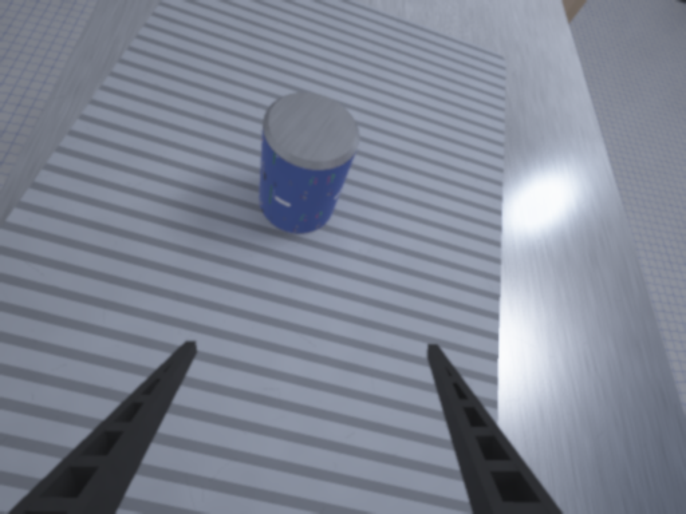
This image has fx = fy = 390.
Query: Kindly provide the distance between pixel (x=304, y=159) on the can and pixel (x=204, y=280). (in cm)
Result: 14 centimetres.
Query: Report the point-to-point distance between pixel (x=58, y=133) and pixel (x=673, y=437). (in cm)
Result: 65 centimetres.
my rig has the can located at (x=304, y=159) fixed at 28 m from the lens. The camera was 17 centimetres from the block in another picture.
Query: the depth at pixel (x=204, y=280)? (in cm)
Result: 34 centimetres.
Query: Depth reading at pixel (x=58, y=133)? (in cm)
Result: 37 centimetres.
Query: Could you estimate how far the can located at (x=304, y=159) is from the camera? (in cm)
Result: That 28 m doesn't fit this picture. I'd estimate 28 centimetres.
